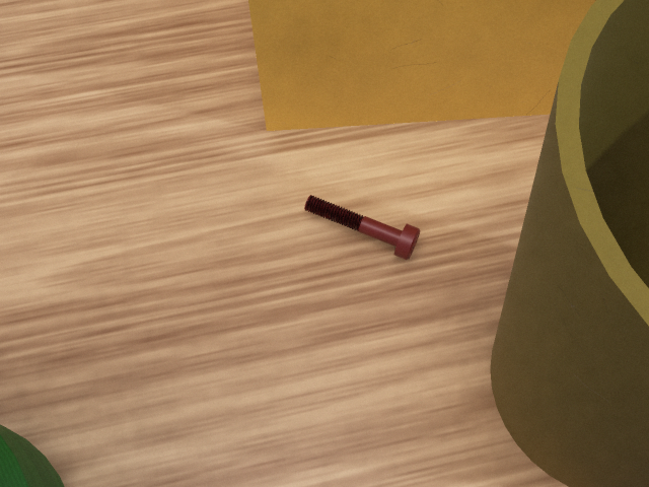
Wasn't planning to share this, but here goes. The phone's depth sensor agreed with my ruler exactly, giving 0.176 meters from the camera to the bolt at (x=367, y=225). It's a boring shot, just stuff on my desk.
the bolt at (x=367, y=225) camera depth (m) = 0.176
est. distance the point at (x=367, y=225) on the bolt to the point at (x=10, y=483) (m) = 0.094
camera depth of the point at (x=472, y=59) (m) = 0.175
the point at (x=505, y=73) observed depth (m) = 0.181
